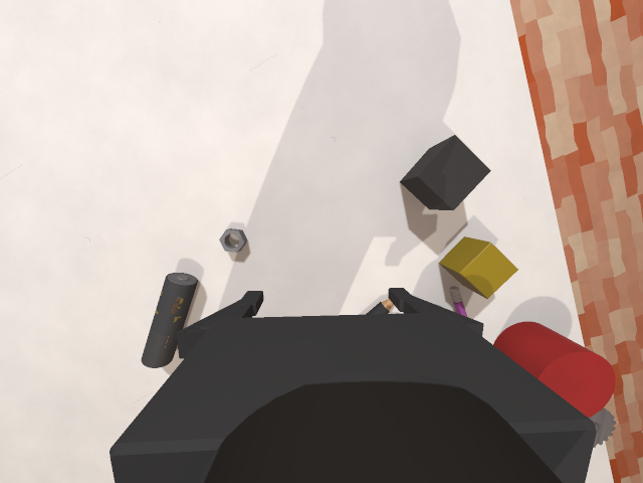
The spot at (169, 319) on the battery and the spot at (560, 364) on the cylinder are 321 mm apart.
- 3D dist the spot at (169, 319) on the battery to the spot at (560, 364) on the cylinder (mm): 321
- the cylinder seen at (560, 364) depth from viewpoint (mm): 175
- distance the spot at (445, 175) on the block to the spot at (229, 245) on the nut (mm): 185
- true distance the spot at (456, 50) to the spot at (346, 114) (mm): 101
